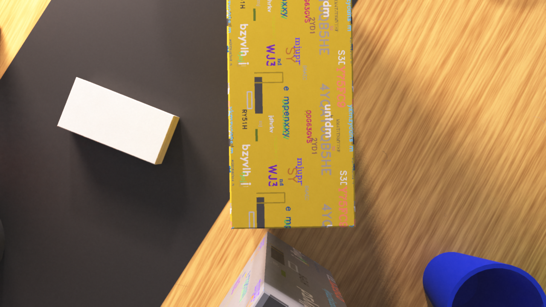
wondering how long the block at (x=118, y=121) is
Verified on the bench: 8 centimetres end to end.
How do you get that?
Real span = 8.0 cm (as stated)
Answer: 8.0 cm
